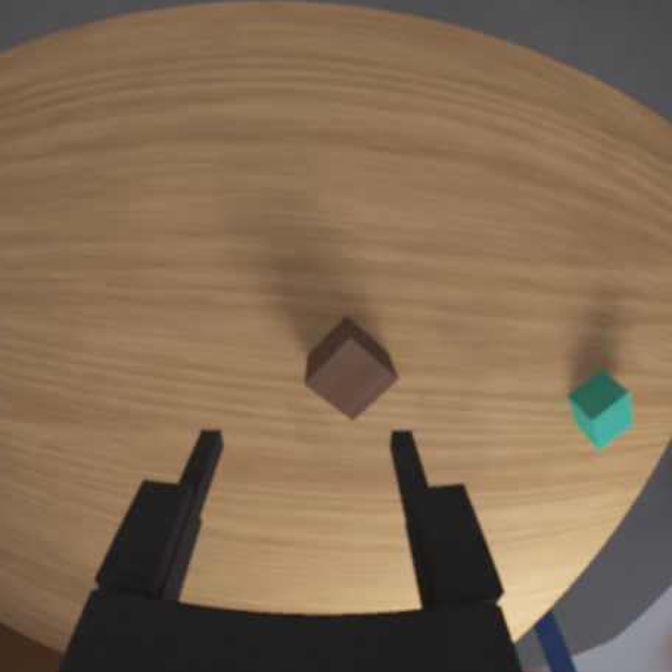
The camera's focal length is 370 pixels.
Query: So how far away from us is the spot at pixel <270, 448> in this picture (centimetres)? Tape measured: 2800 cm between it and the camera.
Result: About 26.7 cm, going by the photo. Is 2800 cm a typo?
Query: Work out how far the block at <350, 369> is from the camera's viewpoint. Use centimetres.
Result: about 20.3 cm
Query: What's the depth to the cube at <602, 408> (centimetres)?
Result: about 22.6 cm
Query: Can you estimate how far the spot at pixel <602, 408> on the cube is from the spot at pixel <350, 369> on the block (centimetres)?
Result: about 19.5 cm
